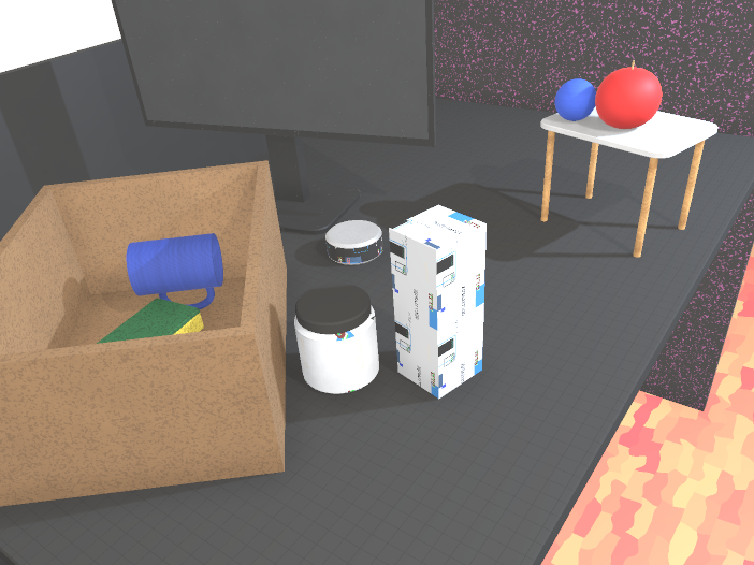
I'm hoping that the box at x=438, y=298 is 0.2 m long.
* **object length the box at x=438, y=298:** 0.206 m.
